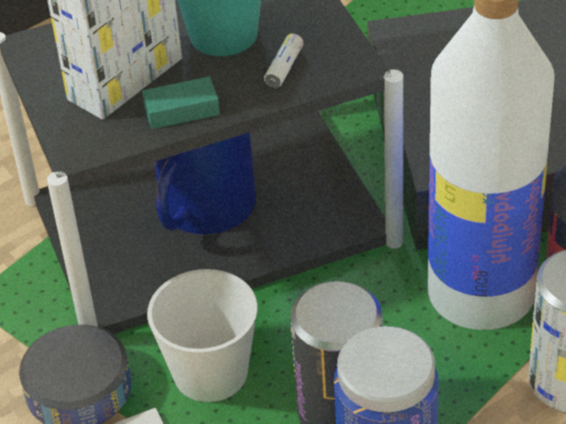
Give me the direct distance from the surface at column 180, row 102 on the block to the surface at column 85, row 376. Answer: My estimate is 22.5 cm.
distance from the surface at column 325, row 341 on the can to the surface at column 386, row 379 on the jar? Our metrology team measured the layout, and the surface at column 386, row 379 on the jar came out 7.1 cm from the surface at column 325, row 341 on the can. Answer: No need to estimate: it's 7.1 cm.
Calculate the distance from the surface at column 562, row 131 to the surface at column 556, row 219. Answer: 14.9 cm
